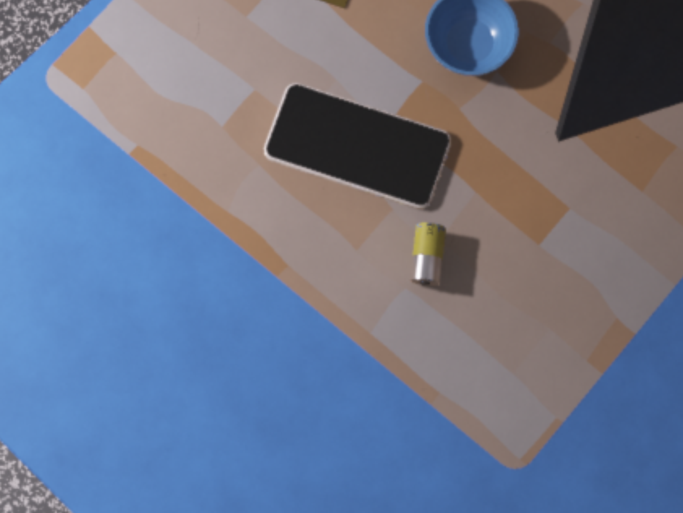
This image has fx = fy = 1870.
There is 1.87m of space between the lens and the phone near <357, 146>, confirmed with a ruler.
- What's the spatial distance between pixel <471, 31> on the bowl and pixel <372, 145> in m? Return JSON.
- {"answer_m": 0.16}
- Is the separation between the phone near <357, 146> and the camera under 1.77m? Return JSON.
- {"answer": false}
